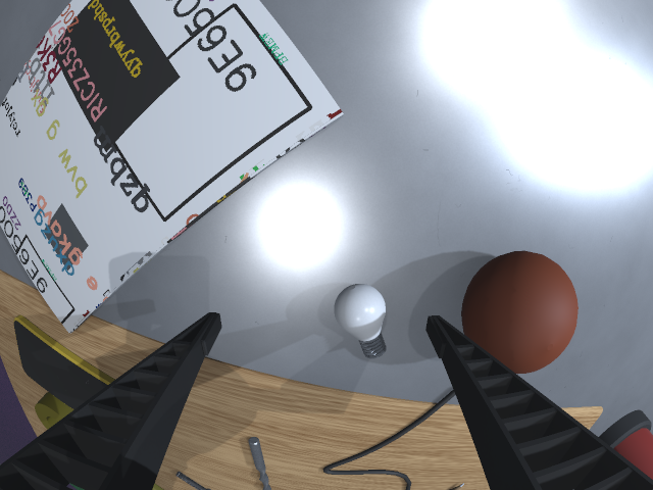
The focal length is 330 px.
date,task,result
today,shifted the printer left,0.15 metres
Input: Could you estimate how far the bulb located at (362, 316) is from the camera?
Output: I'd say 0.14 metres.
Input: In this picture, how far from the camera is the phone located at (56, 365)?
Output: I'd say 0.18 metres.
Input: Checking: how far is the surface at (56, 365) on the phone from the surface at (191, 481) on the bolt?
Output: Just about 0.15 metres.
